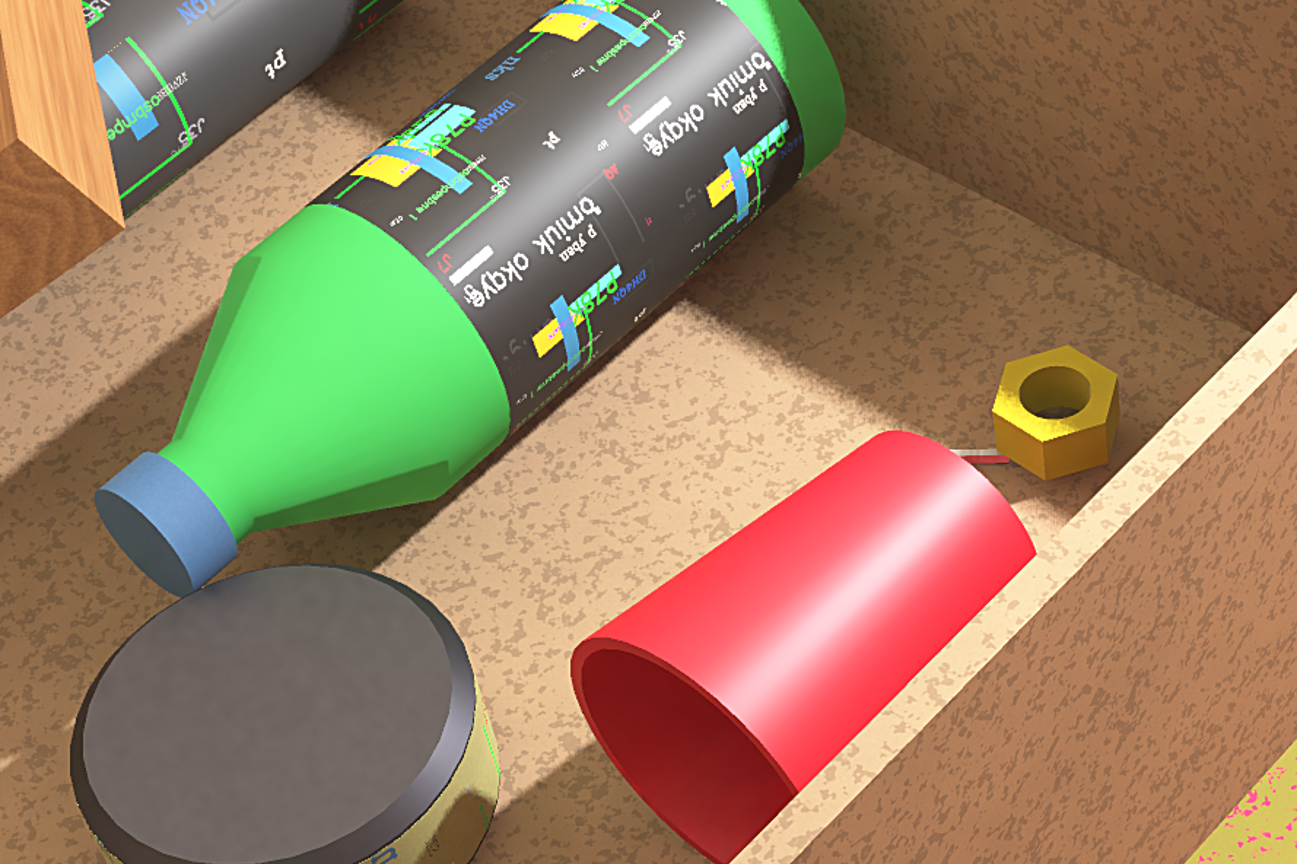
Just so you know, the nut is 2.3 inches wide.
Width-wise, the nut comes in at 2.3 inches.
